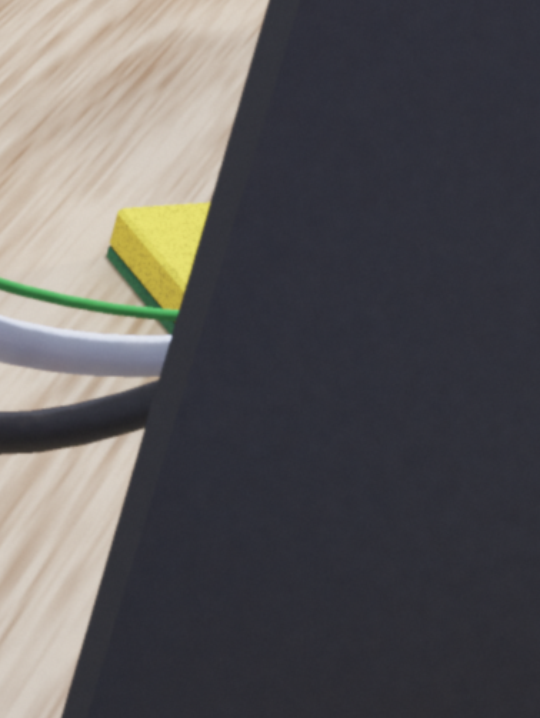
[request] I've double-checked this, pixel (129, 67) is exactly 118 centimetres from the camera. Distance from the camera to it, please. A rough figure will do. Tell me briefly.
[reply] 118 centimetres.
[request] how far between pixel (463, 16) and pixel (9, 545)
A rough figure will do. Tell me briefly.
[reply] 46 centimetres
